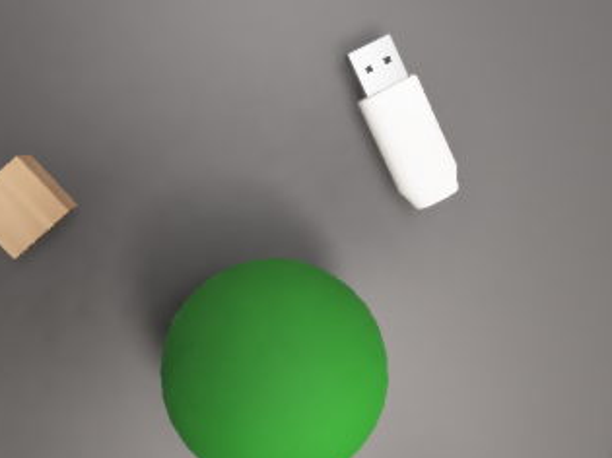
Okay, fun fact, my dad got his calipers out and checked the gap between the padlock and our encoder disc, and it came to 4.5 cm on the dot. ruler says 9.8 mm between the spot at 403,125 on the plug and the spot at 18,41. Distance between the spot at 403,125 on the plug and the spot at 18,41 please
9.8 mm can't be right. It looks like about 9.8 cm.
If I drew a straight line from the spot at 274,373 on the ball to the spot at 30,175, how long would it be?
about 7.3 cm
